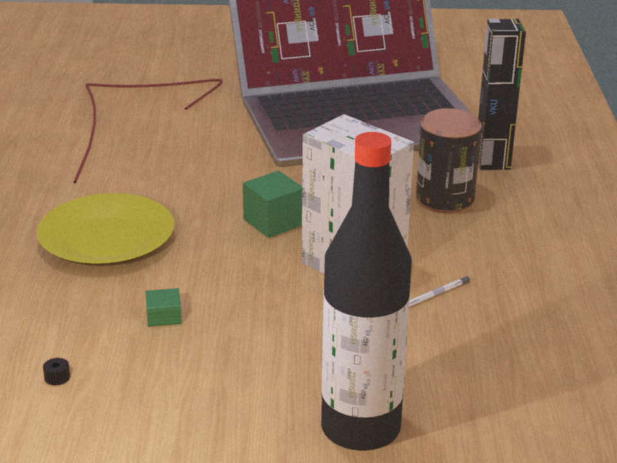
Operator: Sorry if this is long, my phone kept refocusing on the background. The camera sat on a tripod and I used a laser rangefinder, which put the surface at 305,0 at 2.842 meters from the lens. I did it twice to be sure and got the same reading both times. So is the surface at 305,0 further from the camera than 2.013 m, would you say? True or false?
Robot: True
